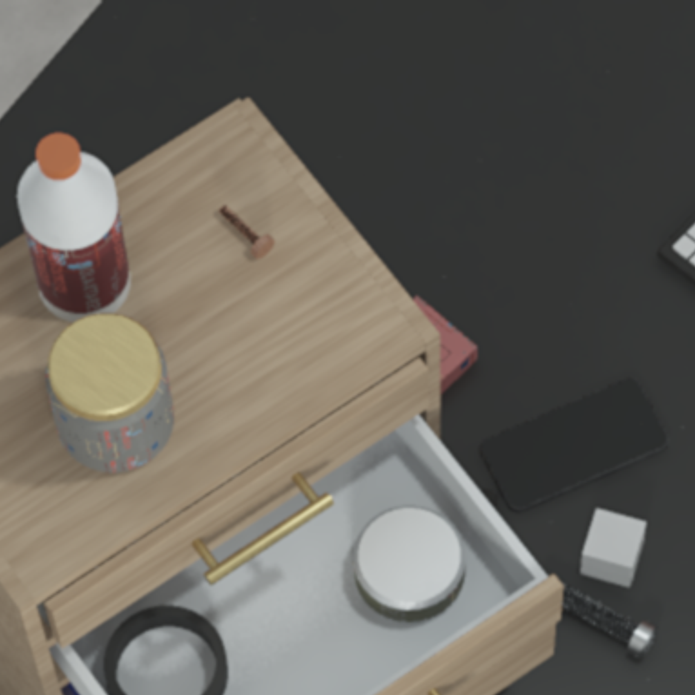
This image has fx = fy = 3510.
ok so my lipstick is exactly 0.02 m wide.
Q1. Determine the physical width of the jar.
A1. 0.08 m.

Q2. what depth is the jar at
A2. 2.45 m.

